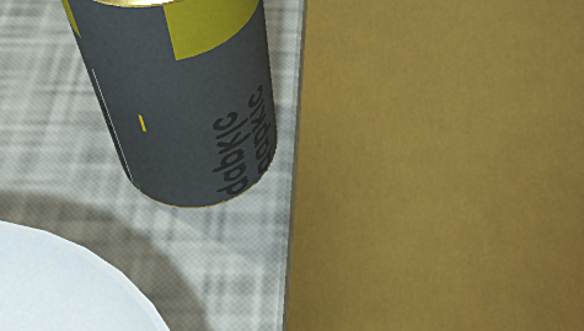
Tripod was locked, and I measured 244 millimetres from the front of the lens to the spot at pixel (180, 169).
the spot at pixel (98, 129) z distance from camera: 284 millimetres
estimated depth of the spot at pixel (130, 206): 267 millimetres
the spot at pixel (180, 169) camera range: 244 millimetres
